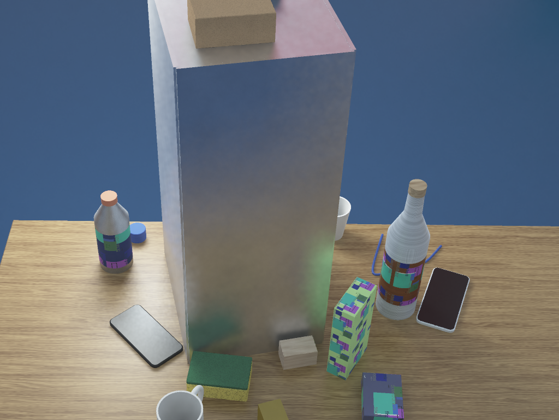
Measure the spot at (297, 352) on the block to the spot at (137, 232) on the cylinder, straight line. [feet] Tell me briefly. Estimated: 1.4 feet.
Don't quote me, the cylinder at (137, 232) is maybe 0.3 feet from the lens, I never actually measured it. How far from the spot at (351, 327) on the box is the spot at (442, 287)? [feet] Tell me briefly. About 1.1 feet.
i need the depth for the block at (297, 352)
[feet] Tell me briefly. It's about 5 feet away.
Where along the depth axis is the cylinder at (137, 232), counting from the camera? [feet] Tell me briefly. About 5.8 feet.
